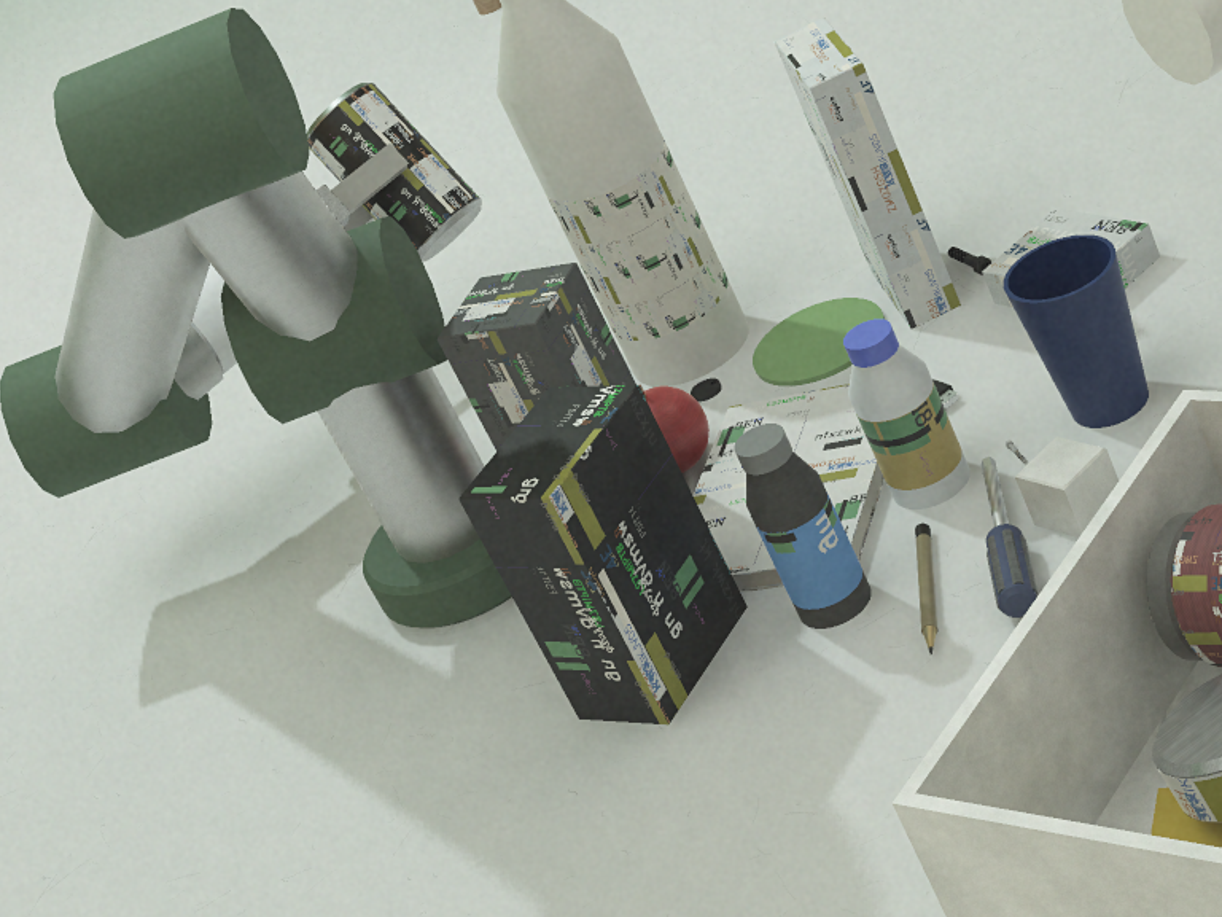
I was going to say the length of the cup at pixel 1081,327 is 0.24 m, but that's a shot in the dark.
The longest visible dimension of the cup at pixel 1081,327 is 0.11 m.
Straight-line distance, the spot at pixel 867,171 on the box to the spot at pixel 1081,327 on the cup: 0.23 m.
